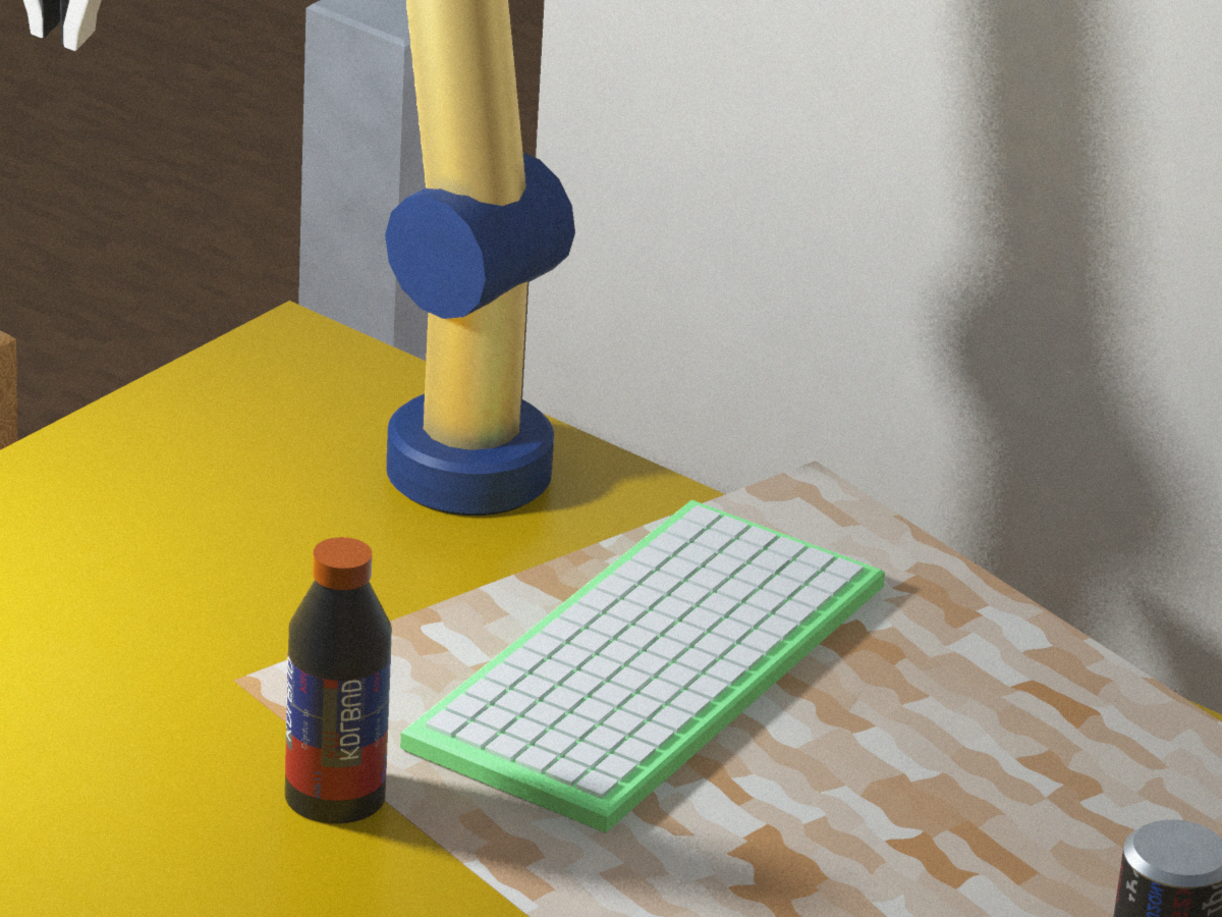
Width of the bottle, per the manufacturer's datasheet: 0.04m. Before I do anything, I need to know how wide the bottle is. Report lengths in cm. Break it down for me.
Real size = 4.0 cm (given)
Answer: 4.0 cm
